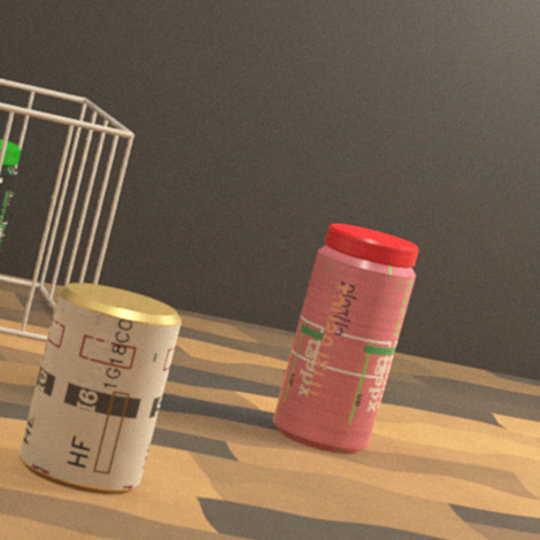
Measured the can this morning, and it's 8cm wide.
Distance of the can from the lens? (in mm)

1273 mm

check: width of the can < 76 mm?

no

